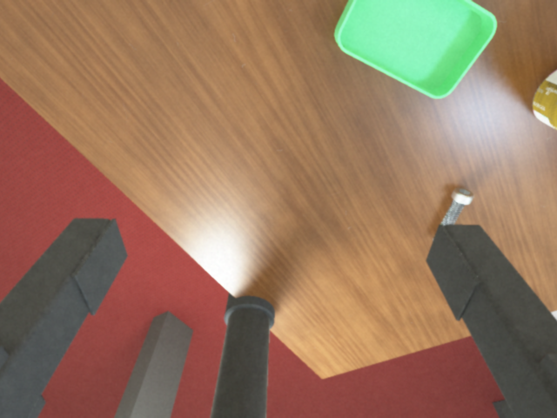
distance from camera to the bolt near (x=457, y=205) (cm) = 43.1
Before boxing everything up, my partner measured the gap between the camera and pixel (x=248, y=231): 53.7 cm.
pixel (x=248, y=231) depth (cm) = 53.7
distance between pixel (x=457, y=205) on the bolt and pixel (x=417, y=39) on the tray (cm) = 23.5
